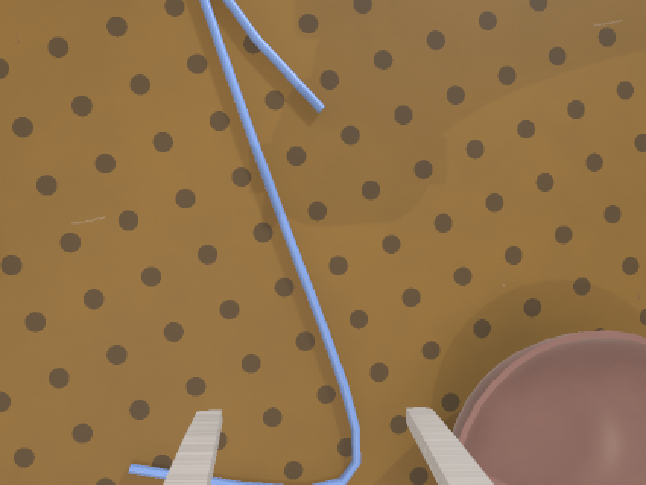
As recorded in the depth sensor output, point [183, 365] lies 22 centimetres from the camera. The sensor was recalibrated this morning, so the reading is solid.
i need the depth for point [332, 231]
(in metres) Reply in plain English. 0.232 m.
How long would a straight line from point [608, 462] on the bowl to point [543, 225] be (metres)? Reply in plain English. Straight line: 0.118 m.
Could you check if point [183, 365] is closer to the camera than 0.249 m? Yep
